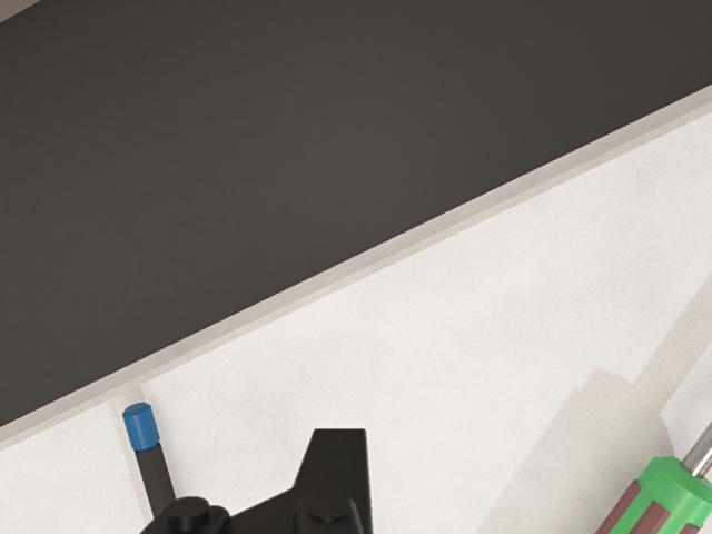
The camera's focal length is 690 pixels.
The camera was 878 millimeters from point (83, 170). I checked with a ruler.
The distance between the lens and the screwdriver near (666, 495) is 173 millimeters.
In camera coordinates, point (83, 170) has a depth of 878 millimeters.
